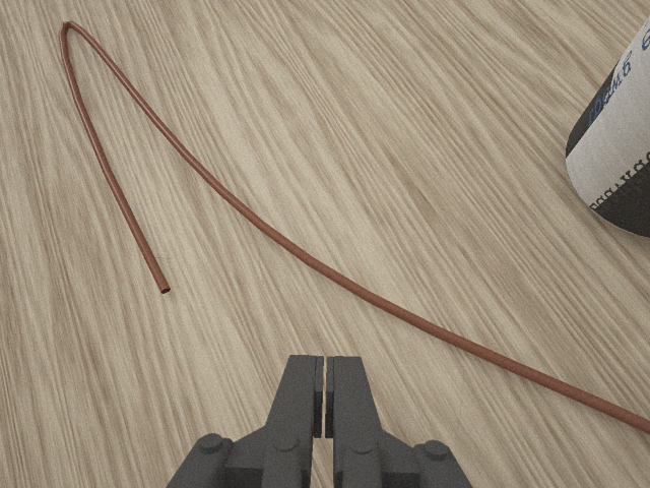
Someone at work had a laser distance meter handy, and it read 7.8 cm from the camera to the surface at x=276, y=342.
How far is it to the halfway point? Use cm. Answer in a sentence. That would be 3.9 cm.
